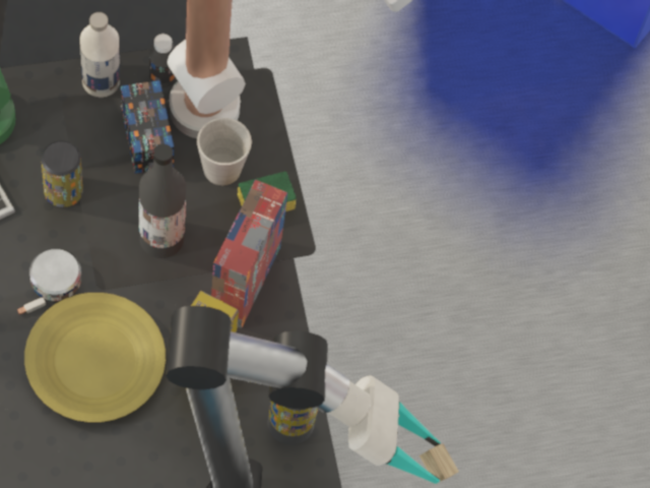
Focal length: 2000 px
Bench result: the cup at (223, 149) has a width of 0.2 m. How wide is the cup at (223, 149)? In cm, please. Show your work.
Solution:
Real size = 20.0 cm, as given
No estimate is needed, so the answer is 20.0 cm.
